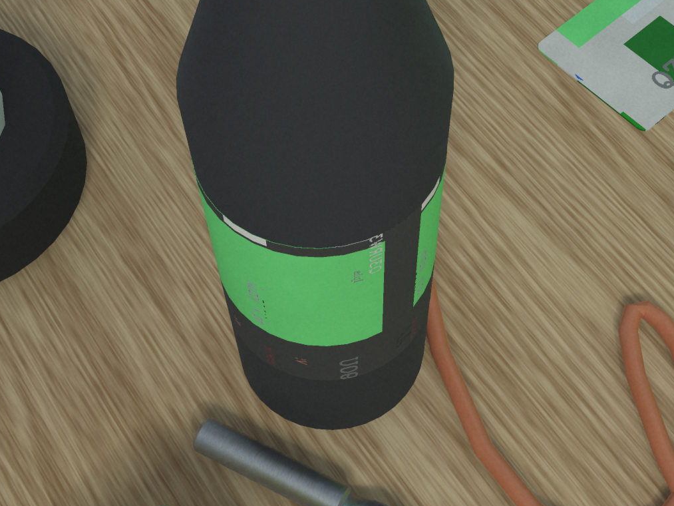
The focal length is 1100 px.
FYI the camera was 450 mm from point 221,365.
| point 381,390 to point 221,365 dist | 74 mm |
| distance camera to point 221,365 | 450 mm |
